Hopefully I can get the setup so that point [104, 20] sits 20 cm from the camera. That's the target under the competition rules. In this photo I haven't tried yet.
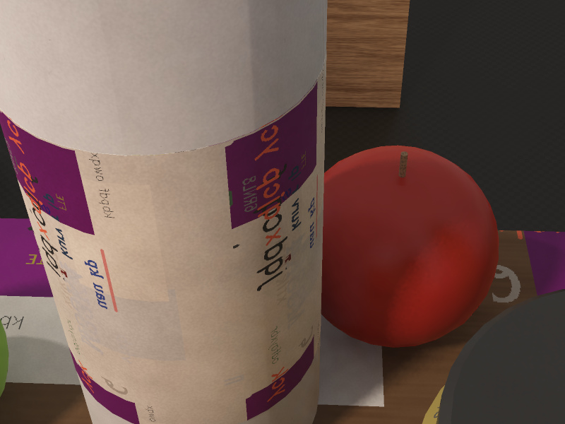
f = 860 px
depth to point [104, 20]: 17.2 cm.
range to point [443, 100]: 175.6 cm.
